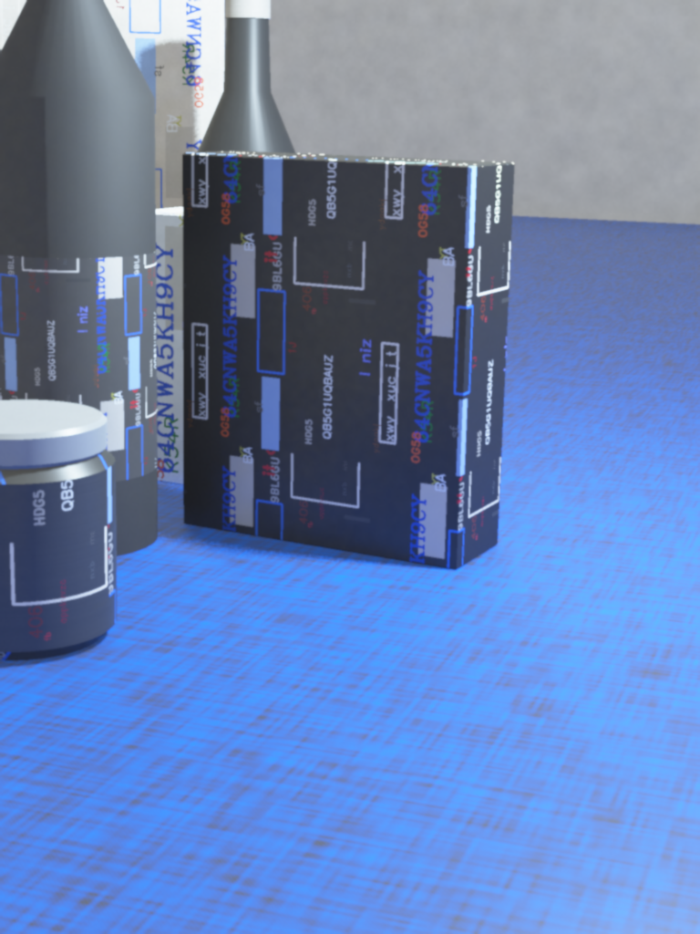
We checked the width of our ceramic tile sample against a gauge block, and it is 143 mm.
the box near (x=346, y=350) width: 176 mm
